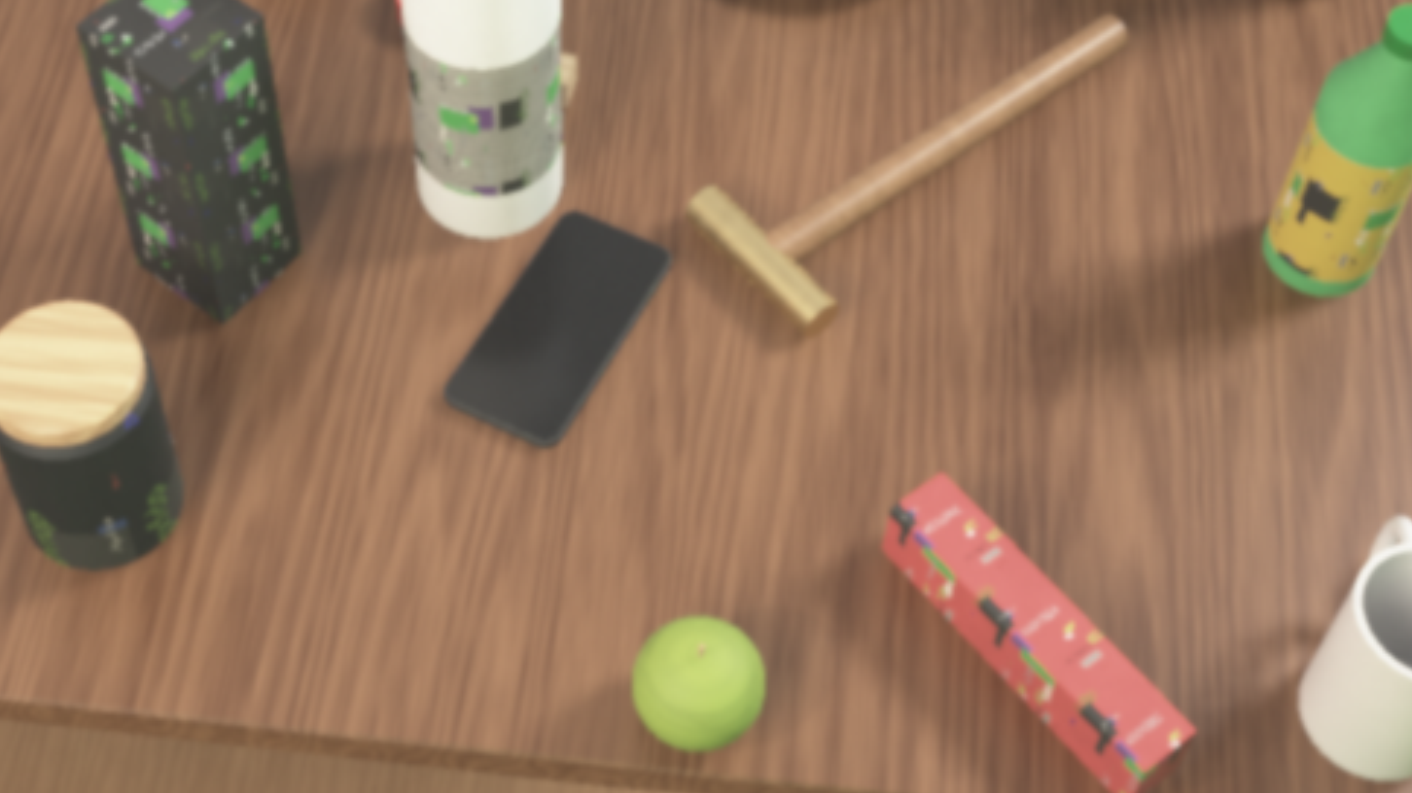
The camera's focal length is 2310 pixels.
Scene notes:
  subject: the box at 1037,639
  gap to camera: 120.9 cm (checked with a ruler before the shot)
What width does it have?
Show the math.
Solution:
Depth = 120.9 cm (from the question)
Edge pixels: (999, 671), (1070, 602)
Span in pixels = √((1070 − 999)² + (671 − 602)²) = 99 px
Real span = depth × span in pixels / focal length = 120.9 × 99 / 2310 = 5.2 cm
